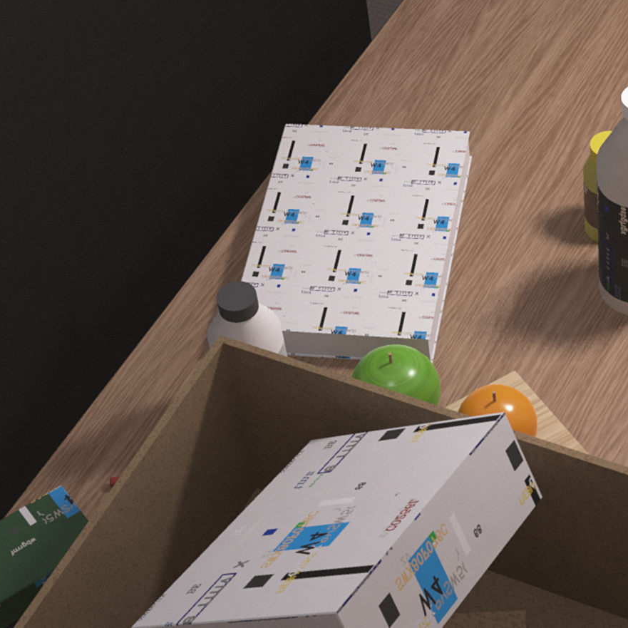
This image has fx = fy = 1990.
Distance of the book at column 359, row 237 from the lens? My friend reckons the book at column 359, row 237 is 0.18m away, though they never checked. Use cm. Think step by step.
Actual size ≈ 16.6 cm
Endpoints: (258, 220), (452, 257)
Apparent size = √((452 − 258)² + (257 − 220)²) = 197 px
Distance from the camera = focal length × actual size / apparent size = 1990 × 16.6 / 197 = 167.7 cm
